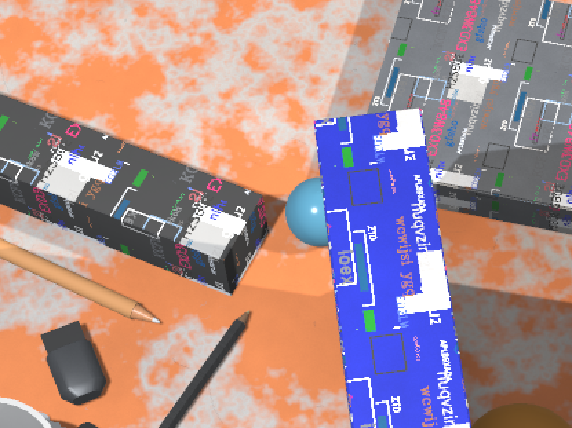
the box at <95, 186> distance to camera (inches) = 44.1
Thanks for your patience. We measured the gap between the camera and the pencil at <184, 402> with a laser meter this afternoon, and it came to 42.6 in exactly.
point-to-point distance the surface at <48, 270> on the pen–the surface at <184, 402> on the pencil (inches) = 4.6
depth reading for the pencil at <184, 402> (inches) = 42.6
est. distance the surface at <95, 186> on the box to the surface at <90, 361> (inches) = 4
